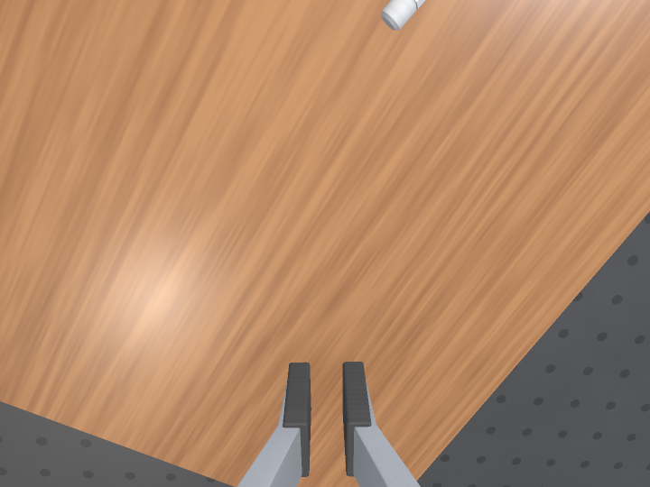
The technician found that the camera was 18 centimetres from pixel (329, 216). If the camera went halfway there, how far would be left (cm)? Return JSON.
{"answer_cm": 9}
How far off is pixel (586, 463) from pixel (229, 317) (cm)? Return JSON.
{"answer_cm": 20.6}
